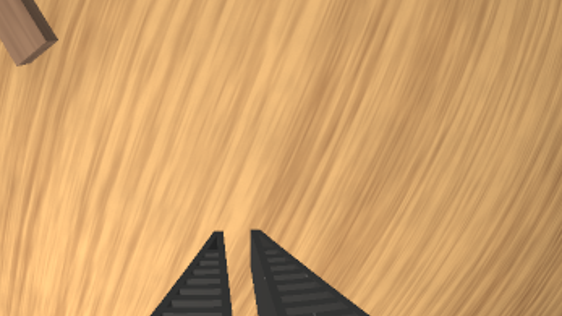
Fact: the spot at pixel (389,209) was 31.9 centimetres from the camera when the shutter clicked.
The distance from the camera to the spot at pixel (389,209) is 31.9 centimetres.
